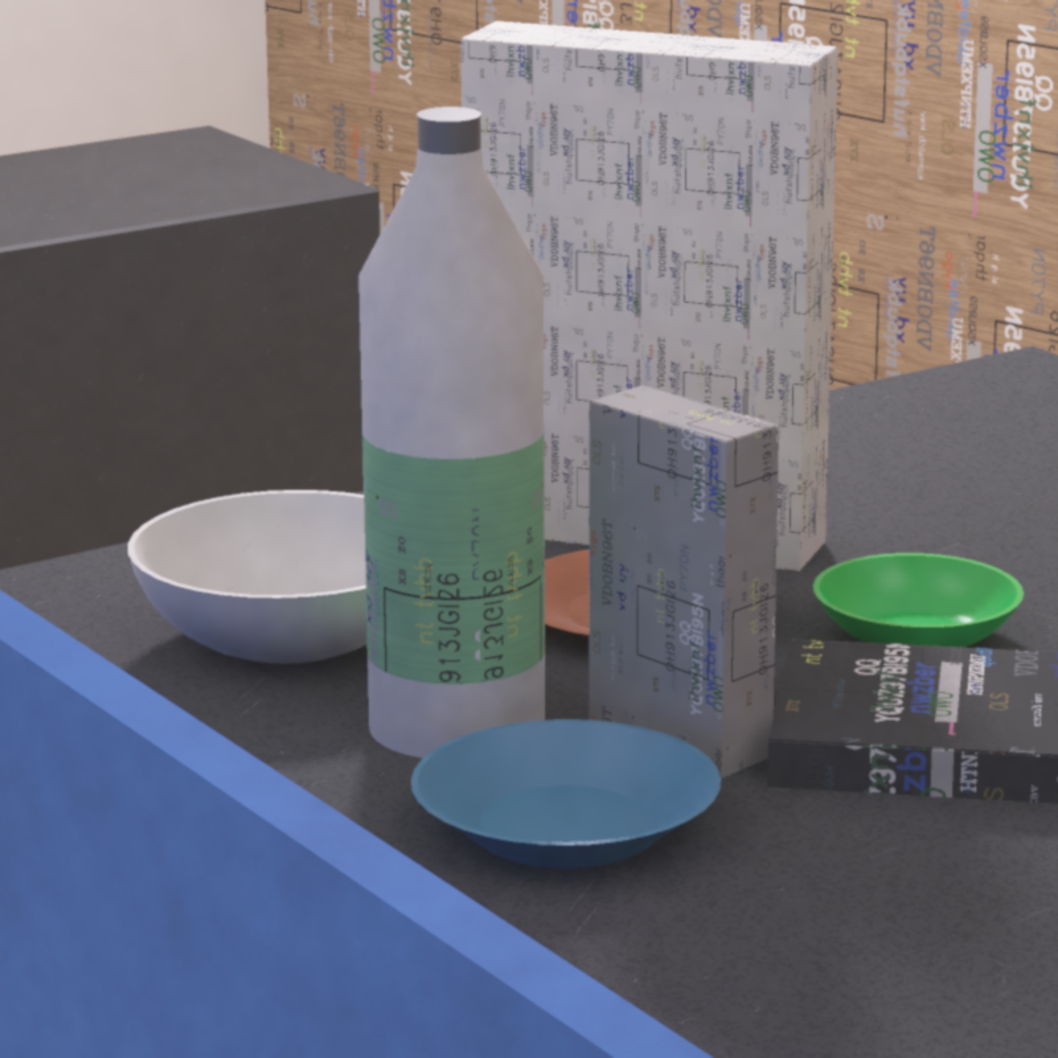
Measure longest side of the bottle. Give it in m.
Approx. 0.31 m.

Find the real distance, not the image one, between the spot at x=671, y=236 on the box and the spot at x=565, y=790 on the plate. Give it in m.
Approx. 0.39 m.

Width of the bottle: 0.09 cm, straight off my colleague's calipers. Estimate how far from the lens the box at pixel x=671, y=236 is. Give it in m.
Approx. 1.86 m.

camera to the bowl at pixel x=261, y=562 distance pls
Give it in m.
Approx. 1.85 m.

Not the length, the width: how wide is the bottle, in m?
About 0.09 m, going by the photo. Is 0.09 cm a typo?

